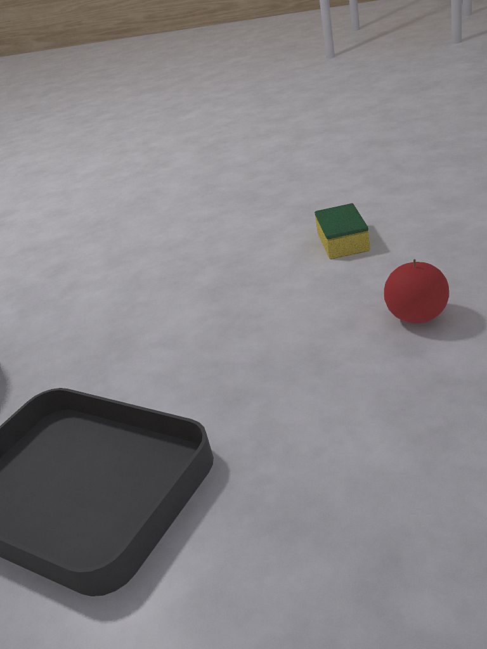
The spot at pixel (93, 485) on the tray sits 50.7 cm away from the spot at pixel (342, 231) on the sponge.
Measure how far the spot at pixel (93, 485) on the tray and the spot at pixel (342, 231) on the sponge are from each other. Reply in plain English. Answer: Straight line: 50.7 cm.
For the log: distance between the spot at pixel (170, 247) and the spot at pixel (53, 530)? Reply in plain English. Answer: It comes to 58.6 cm.
